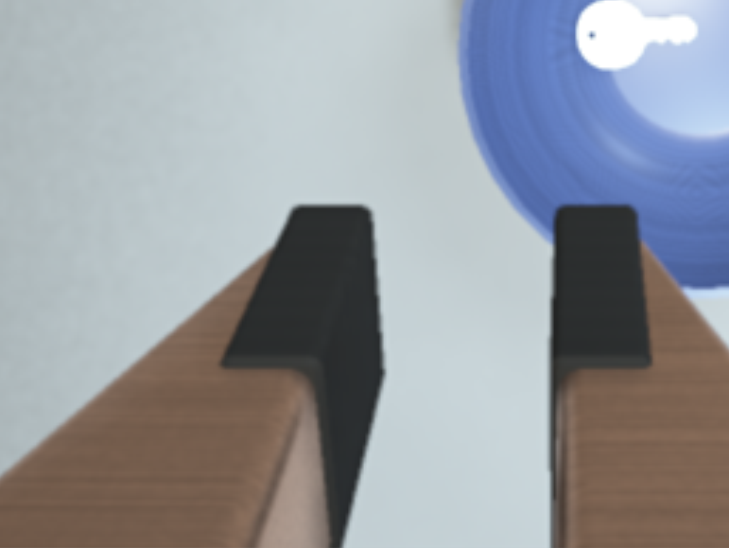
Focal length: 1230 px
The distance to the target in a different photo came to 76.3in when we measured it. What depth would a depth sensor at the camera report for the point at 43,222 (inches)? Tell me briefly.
About 19.6in from the camera.
